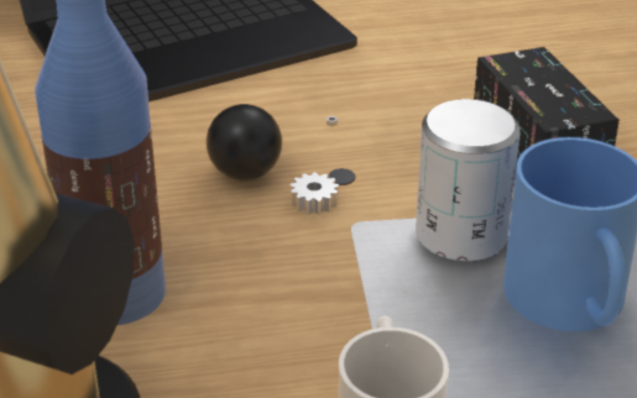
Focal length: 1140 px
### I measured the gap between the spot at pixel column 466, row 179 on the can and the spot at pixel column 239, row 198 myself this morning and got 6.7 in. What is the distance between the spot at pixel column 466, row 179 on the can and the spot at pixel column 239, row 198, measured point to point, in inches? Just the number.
6.7

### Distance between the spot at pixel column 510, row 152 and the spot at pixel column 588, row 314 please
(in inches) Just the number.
4

